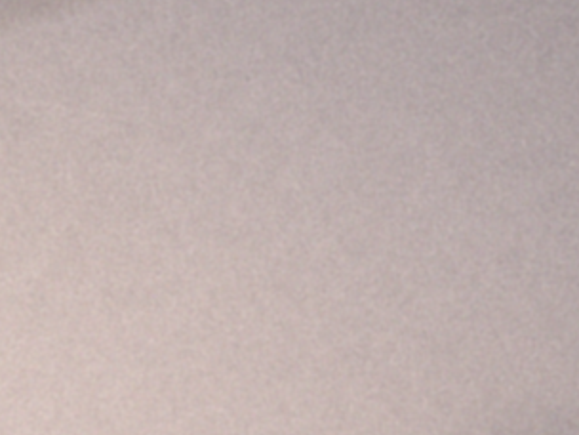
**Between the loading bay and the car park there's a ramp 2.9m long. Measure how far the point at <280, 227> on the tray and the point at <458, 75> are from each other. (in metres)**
0.037

